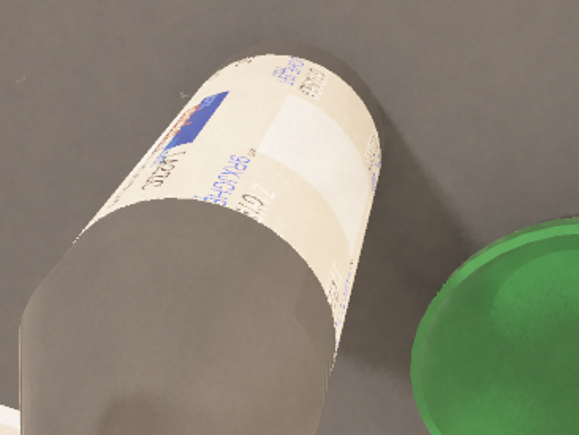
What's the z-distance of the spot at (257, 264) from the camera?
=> about 175 millimetres
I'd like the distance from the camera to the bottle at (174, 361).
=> about 156 millimetres
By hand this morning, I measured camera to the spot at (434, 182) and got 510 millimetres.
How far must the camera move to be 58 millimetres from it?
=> 452 millimetres
